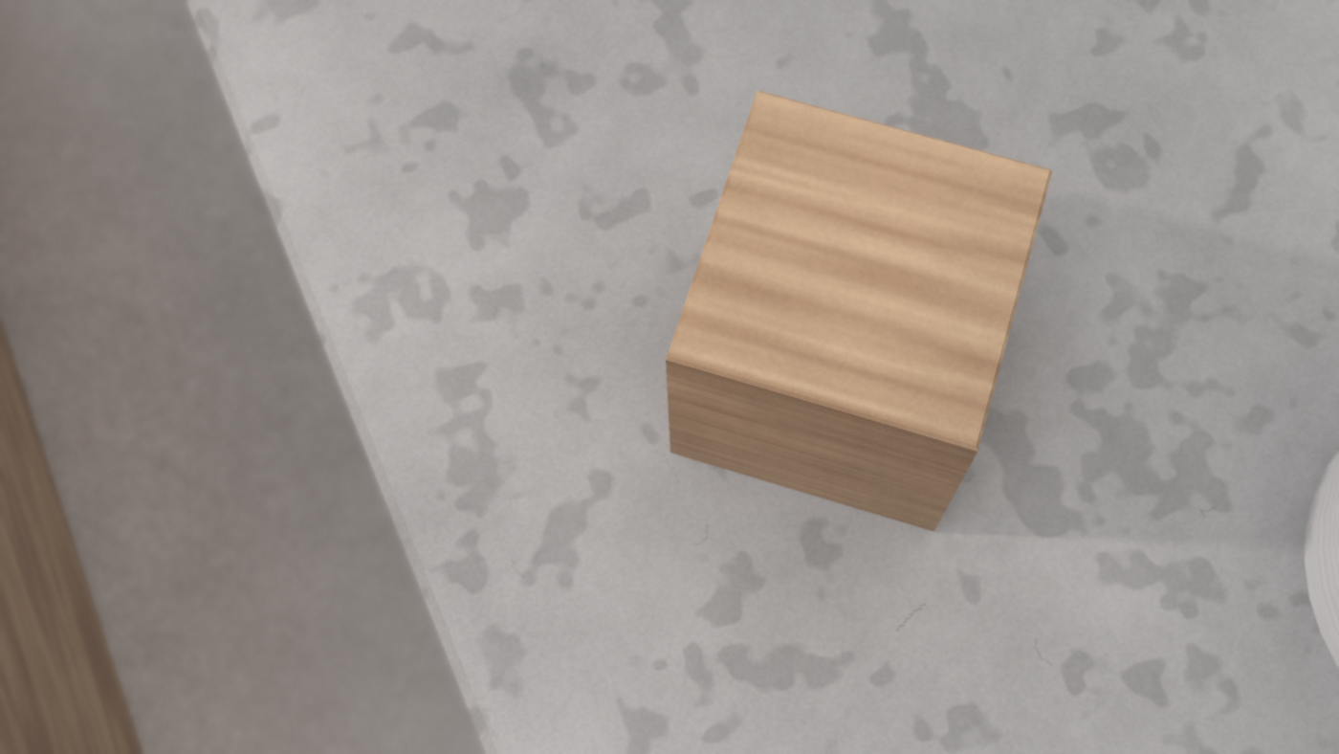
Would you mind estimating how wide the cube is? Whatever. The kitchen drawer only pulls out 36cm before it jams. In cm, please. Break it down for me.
Depth ≈ 24.0 cm
Opposite edges: (697, 270), (1003, 353)
Apparent span = √((1003 - 697)² + (353 - 270)²) = 317 px
Focal length ≈ 1640 px
Physical span = depth × apparent span / focal length = 24.0 × 317 / 1640 = 4.6 cm
